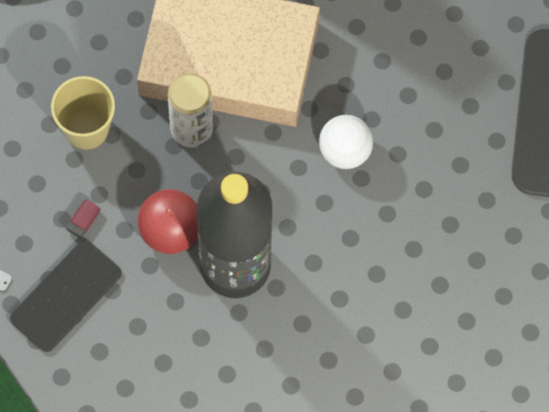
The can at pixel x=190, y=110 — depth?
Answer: Roughly 363 centimeters.
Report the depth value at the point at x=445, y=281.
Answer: Looks like 371 centimeters.
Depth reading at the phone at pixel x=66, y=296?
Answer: Its depth is about 369 centimeters.
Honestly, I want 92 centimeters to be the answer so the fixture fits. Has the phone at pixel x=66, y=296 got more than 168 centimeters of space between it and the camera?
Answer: yes
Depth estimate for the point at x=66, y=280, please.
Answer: Roughly 369 centimeters.
